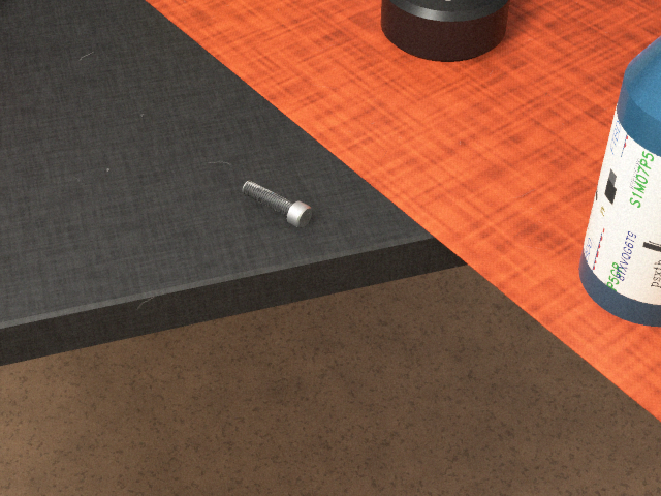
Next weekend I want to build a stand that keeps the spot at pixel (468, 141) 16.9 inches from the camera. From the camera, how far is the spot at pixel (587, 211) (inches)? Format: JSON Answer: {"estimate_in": 21.9}
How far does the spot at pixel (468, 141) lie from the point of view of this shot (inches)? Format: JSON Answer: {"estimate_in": 23.5}
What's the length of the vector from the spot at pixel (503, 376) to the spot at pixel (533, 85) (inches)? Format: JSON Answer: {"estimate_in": 34.4}
